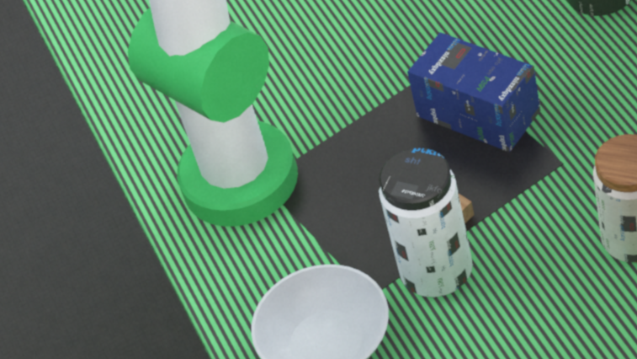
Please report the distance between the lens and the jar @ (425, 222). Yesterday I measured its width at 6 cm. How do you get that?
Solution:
Real size: about 6.0 cm (as stated)
Edge pixels: (389, 231), (461, 213)
Size in pixels = sqrt((461 - 389)^2 + (231 - 213)^2) = 74 px
Focal length: about 1770 px
Depth = focal length * real size / size in pixels = 1770 * 6.0 / 74 = 143.5 cm
